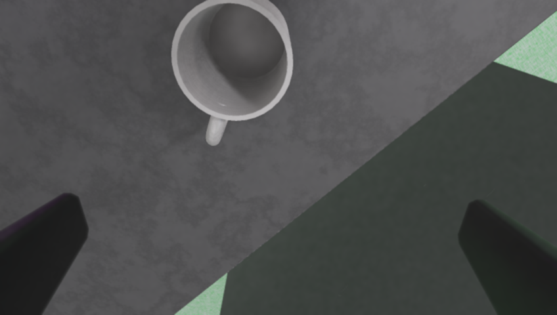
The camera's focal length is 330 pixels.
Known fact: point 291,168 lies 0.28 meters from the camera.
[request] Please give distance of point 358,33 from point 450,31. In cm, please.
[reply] 6.3cm
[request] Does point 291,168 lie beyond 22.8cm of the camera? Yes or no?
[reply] Yes
